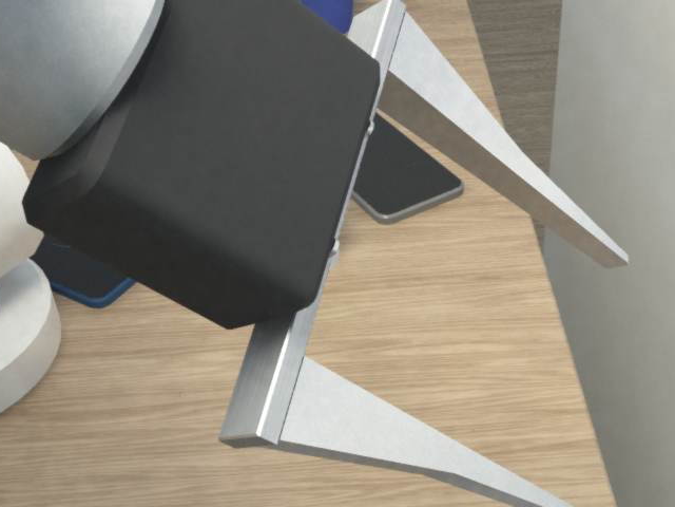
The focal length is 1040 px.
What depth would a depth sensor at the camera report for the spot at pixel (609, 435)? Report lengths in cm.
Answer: 106.2 centimetres
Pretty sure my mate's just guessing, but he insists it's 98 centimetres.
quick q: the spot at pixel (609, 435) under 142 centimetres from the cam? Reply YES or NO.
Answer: YES
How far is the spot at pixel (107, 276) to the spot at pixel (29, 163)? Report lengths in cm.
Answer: 17.6 centimetres
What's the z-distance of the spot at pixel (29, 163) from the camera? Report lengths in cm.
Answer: 80 centimetres
